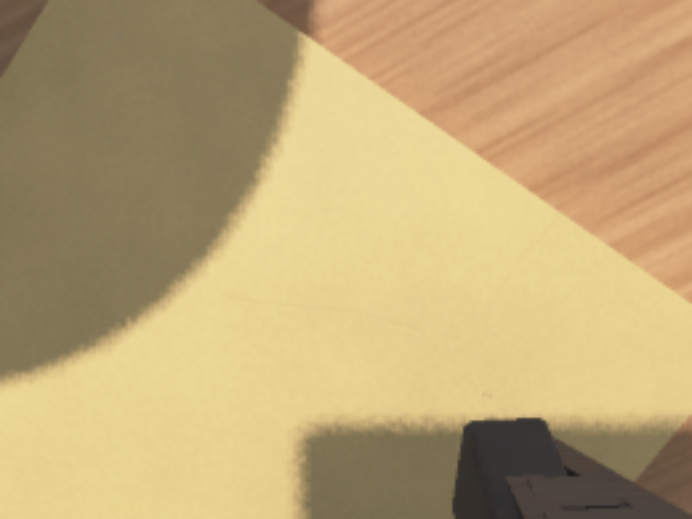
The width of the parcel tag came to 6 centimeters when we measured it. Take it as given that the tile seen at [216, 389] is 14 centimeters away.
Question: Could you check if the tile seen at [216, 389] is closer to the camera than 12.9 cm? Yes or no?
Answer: no

